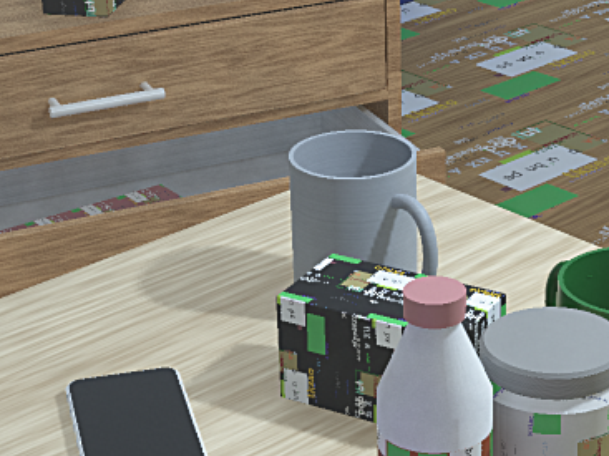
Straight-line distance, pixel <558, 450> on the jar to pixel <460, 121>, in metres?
2.367
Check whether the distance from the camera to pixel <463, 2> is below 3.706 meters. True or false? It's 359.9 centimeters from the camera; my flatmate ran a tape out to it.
true
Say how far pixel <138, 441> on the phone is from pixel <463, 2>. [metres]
2.684
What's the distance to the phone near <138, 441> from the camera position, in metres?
1.006
